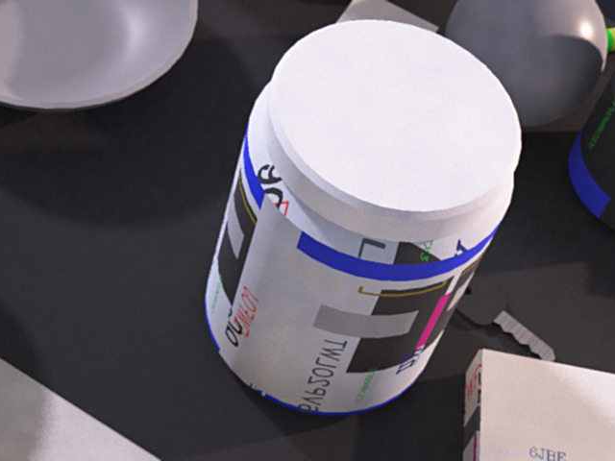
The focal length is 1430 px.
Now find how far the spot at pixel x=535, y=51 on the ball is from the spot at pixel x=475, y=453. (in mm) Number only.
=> 164
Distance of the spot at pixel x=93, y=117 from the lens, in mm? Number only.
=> 570
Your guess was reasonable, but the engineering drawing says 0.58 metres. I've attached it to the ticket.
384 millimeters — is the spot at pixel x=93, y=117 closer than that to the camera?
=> No
